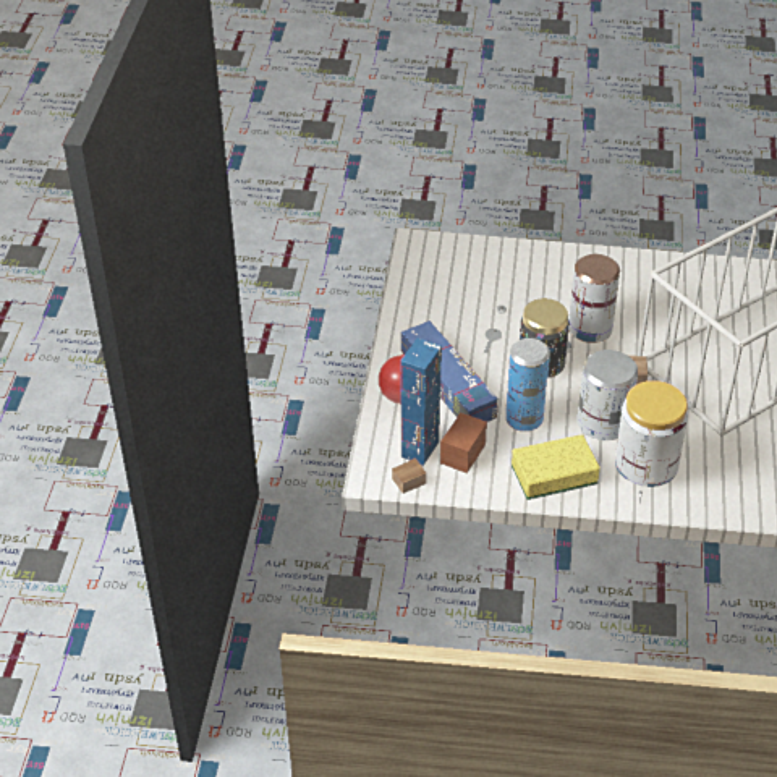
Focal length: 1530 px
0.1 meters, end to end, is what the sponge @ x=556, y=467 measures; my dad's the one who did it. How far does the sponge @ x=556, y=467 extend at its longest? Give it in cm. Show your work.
Real size = 10.0 cm (from the question)
So the length is 10.0 cm.
